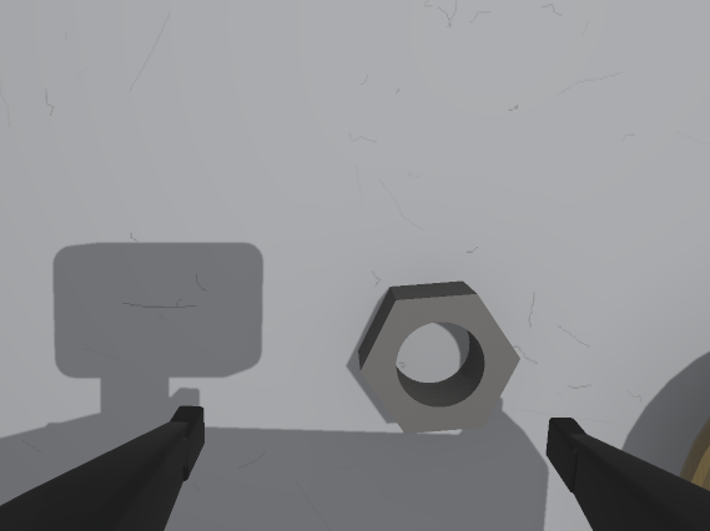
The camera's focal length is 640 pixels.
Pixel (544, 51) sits 0.185m from the camera.
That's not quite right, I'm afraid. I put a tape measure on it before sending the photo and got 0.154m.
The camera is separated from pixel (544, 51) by 0.154m.
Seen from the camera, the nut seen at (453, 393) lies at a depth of 0.155m.
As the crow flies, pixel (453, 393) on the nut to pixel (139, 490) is 0.086m.
